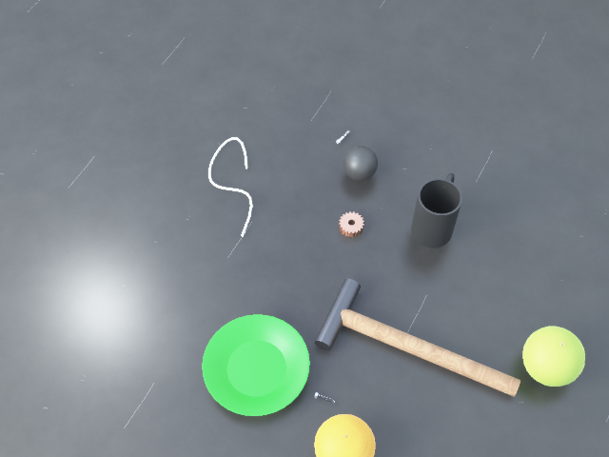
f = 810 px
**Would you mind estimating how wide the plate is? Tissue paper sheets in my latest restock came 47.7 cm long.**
14.9 cm

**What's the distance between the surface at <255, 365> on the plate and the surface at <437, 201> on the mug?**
37.9 cm

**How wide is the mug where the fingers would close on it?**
6.2 cm

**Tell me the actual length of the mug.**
11.1 cm

